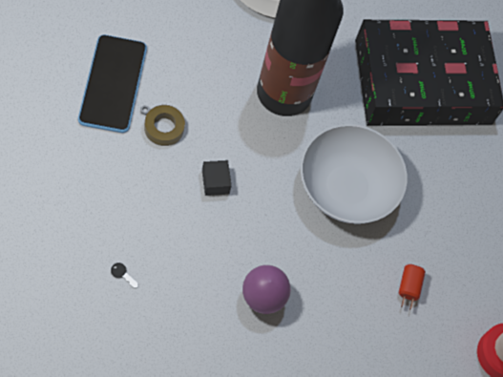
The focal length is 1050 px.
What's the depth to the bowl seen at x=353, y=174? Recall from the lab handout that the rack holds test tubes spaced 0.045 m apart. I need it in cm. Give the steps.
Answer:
Actual span ≈ 15.6 cm
Edges: (305, 150), (402, 198)
Apparent span = √((402 - 305)² + (198 - 150)²) = 108 px
Depth = focal length × actual span / apparent span = 1050 × 15.6 / 108 = 151.7 cm
